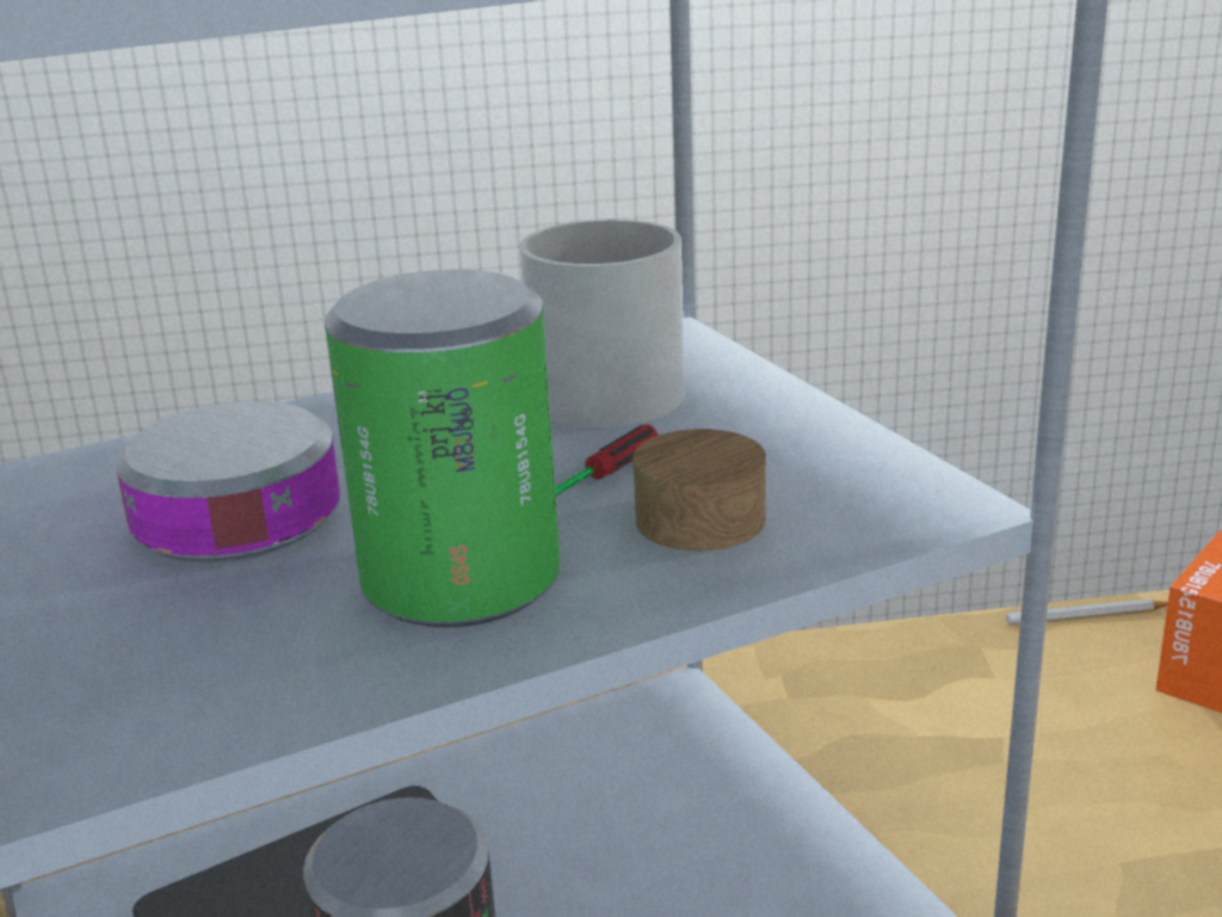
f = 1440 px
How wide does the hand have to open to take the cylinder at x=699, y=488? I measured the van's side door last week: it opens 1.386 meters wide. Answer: Approximately 0.05 meters.
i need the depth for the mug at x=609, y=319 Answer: Approximately 0.634 meters.
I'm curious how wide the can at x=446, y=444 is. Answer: Approximately 0.071 meters.
